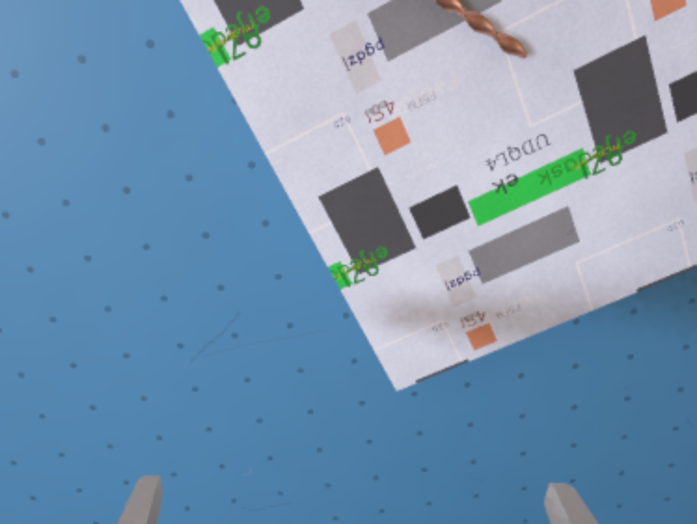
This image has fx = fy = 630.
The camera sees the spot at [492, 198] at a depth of 14.1 centimetres.
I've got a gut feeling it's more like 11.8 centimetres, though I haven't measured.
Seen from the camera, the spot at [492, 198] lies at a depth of 14.1 centimetres.
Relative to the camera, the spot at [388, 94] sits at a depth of 12.8 centimetres.
